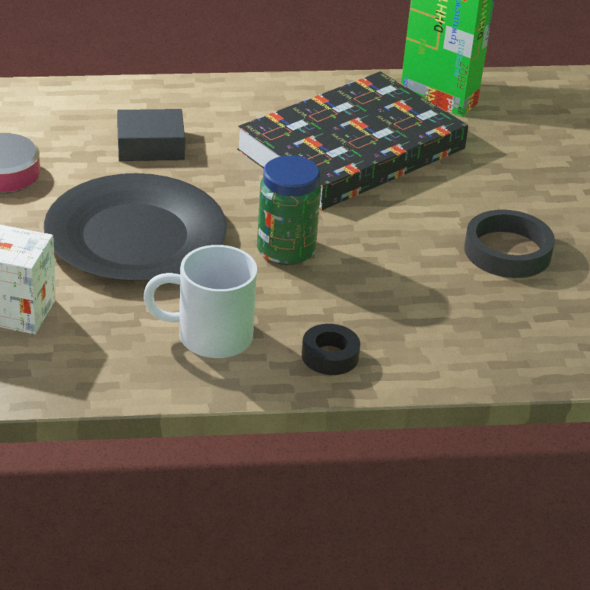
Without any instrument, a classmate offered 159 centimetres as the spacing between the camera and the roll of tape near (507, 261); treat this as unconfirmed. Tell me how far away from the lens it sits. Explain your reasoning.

Actual size ~ 9.3 cm
Endpoints: (466, 235), (552, 252)
Size in the image = sqrt((552 - 466)**2 + (252 - 235)**2) = 88 px
Focal length ~ 1510 px
Distance = focal length * actual size / size in the image = 1510 * 9.3 / 88 = 159.6 cm
